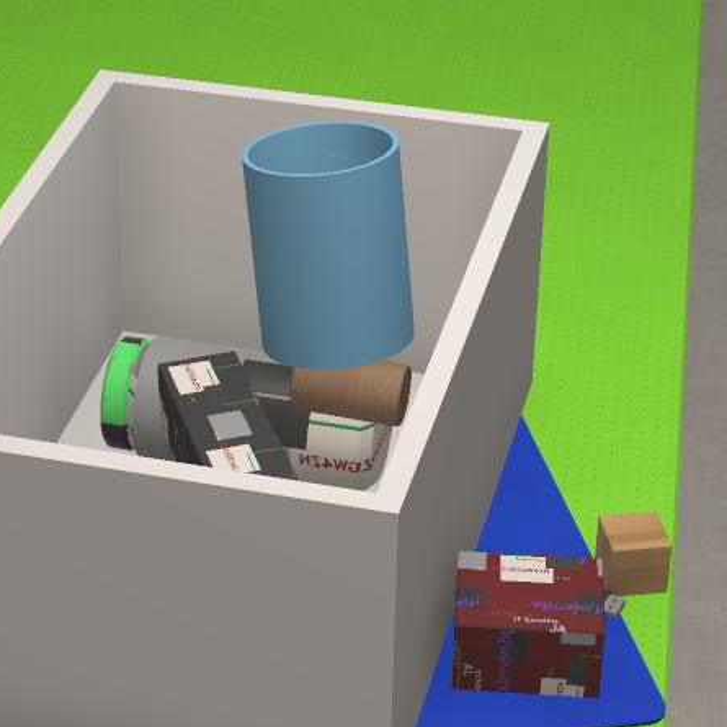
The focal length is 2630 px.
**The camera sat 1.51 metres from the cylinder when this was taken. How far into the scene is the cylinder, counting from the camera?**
The depth is 1.51 metres.

